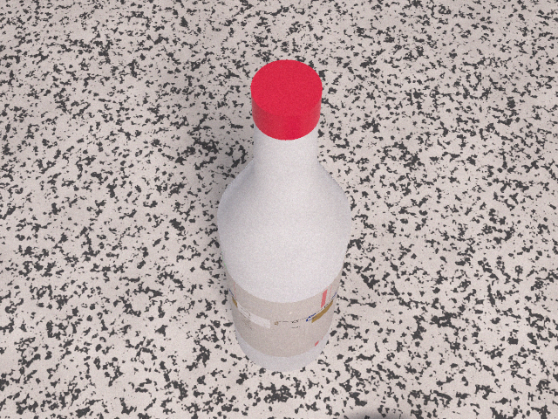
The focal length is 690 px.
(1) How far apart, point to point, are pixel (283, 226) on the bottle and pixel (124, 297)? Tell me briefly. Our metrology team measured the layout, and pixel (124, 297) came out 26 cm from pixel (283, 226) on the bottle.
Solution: 26 cm
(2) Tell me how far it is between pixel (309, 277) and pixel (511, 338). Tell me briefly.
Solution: Straight line: 25 cm.
